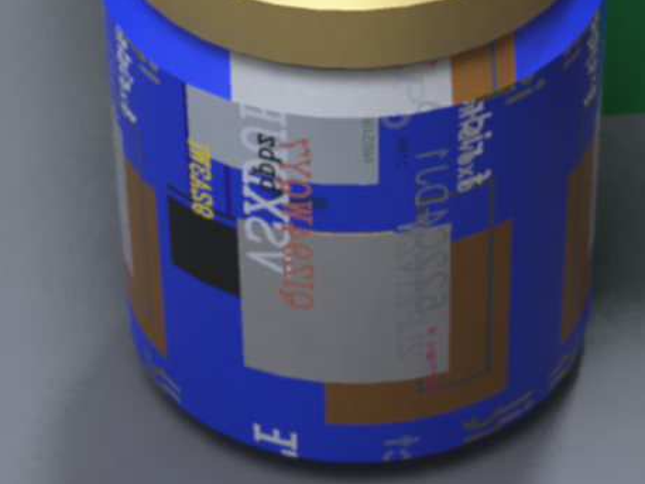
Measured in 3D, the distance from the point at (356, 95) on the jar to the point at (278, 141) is 1.5 centimeters.
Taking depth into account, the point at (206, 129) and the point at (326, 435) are 6.3 centimeters apart.
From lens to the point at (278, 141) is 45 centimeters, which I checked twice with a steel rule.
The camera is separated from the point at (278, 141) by 45 centimeters.
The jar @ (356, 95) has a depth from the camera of 44.5 centimeters.
